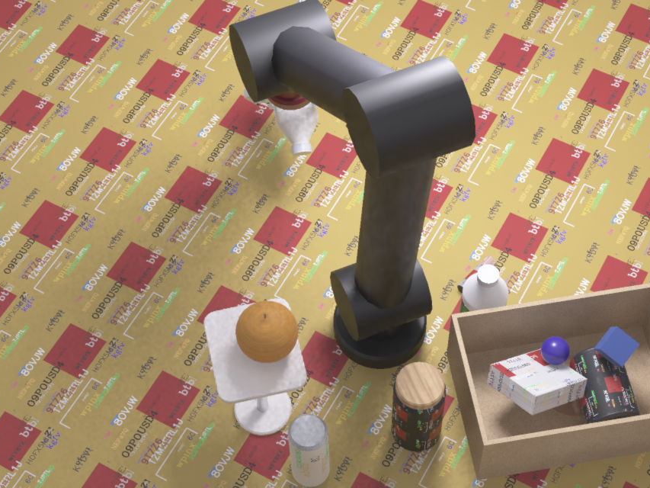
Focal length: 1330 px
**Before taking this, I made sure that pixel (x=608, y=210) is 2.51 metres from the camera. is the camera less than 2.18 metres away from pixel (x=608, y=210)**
No

